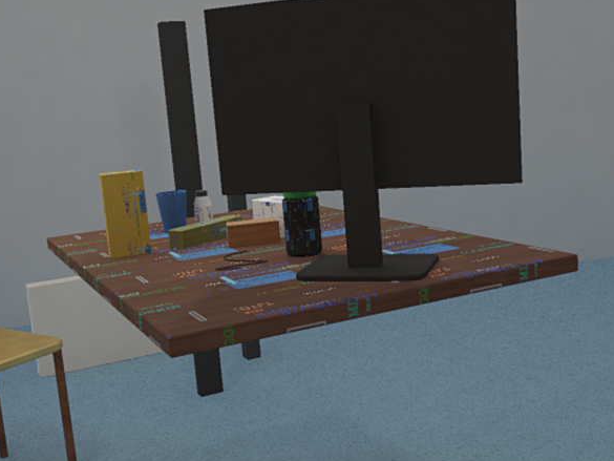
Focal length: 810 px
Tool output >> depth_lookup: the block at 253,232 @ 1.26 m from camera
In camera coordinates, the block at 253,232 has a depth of 1.26 m.
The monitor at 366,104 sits 0.96 m from the camera.
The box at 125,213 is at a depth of 1.25 m.
